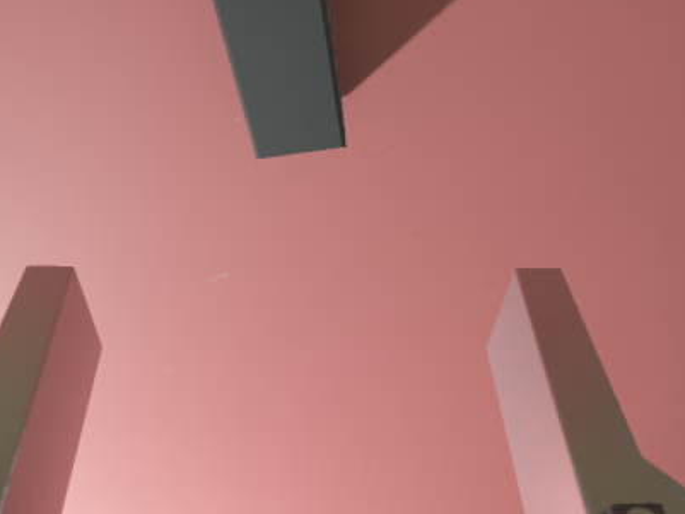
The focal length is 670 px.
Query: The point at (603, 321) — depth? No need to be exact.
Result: ~29 centimetres
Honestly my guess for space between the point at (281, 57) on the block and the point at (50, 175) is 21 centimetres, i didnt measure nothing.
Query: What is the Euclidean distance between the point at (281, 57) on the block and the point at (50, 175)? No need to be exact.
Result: ~10 centimetres
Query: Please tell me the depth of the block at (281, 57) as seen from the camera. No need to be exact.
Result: ~16 centimetres
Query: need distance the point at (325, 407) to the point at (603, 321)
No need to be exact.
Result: ~13 centimetres
